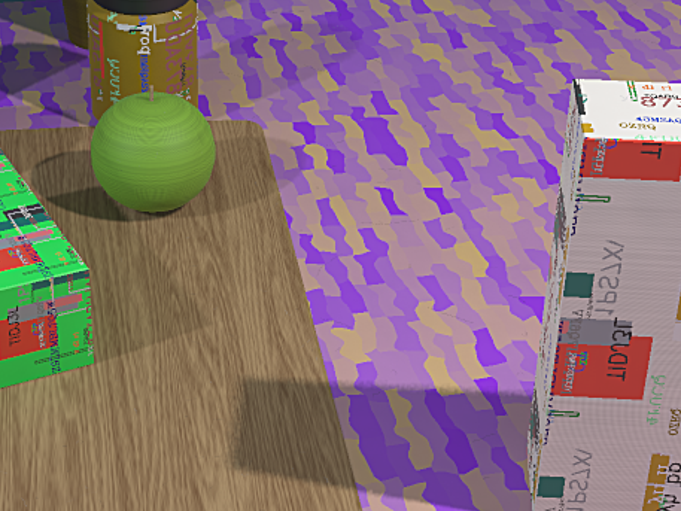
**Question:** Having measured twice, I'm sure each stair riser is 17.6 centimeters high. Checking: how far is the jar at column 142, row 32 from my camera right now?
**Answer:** 115.2 centimeters

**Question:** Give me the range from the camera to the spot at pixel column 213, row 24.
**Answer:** 136.9 centimeters

